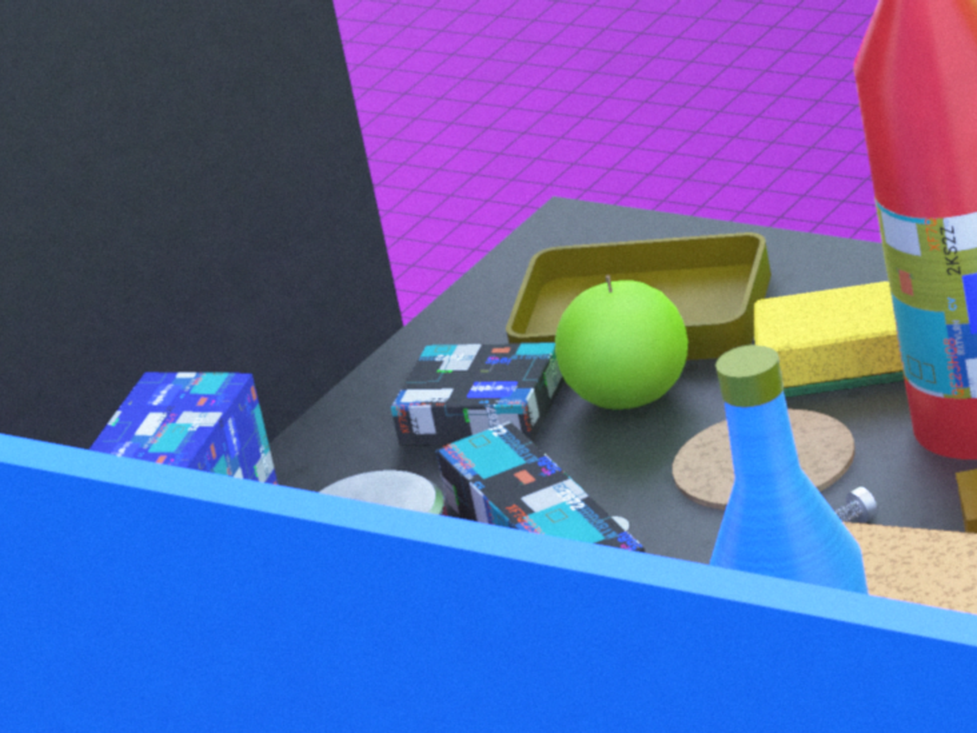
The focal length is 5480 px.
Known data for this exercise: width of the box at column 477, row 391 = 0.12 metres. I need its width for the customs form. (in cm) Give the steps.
Real size ≈ 12.0 cm, as given
So the width is 12.0 cm.
